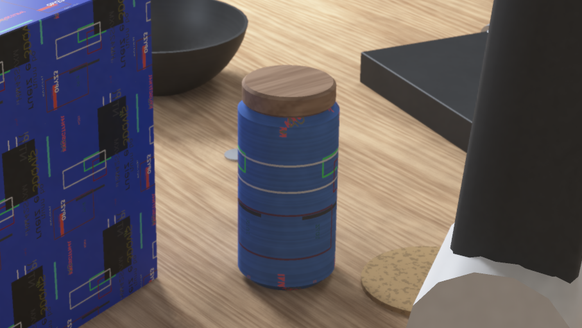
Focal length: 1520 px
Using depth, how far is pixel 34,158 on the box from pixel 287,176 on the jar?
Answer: About 180 millimetres, straight-line.
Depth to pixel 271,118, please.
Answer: 1017 millimetres, roughly.
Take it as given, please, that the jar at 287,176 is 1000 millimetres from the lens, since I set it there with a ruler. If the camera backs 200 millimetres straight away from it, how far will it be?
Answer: Going by the figure you gave, it's 1200 millimetres.
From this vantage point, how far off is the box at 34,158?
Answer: The camera is 914 millimetres from the box at 34,158.
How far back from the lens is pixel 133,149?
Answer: The camera is 996 millimetres from pixel 133,149.
